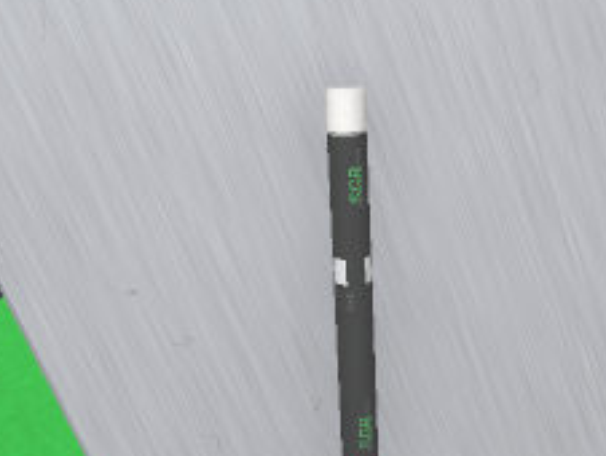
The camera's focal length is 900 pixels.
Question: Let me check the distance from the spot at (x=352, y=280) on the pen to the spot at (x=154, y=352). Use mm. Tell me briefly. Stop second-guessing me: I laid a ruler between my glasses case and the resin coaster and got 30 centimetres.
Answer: It comes to 54 mm.

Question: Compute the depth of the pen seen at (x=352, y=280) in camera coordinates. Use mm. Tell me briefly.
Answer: I'd estimate 210 mm.

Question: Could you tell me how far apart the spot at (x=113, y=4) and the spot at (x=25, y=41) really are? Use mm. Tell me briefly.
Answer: I'd say 22 mm.

